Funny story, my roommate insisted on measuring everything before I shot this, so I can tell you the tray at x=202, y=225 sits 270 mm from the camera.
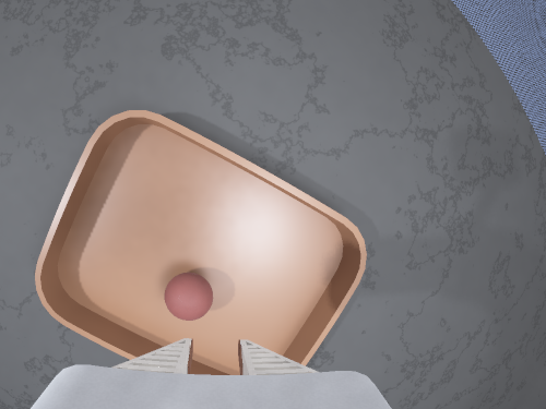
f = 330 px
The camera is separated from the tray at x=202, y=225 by 270 mm.
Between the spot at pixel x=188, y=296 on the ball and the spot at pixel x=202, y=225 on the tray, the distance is 63 mm.
